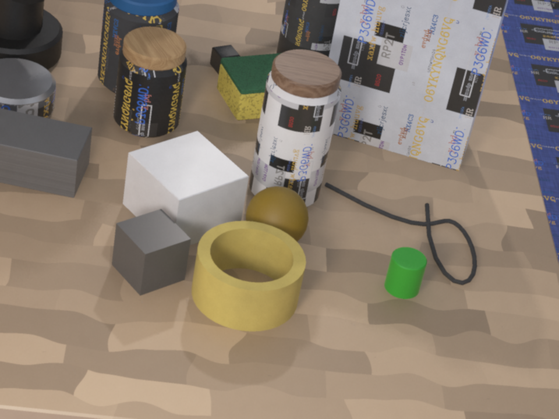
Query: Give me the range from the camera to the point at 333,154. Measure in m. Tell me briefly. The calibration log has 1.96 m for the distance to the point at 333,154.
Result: 1.96 metres from the camera.
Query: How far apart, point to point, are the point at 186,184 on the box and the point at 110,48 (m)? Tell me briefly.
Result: Straight line: 0.31 metres.
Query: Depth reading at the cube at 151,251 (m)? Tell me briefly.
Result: 1.65 metres.
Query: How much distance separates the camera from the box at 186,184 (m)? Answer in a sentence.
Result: The depth is 1.73 metres.
